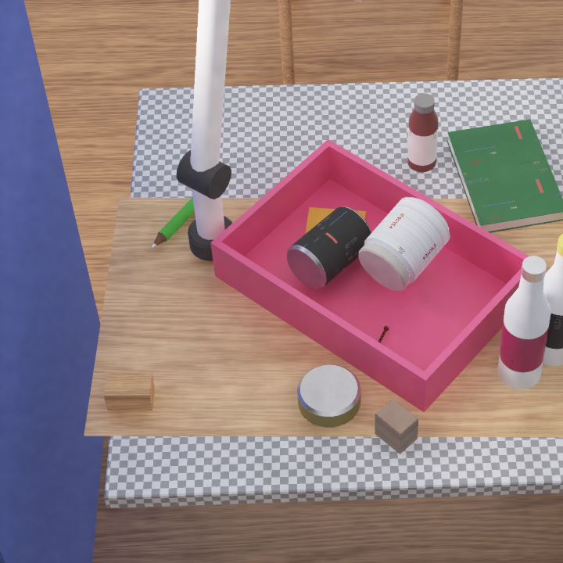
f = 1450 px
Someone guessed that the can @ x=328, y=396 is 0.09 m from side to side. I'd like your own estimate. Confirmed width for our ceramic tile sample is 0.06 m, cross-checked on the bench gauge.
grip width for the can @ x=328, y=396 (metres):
0.08
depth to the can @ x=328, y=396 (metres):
1.94
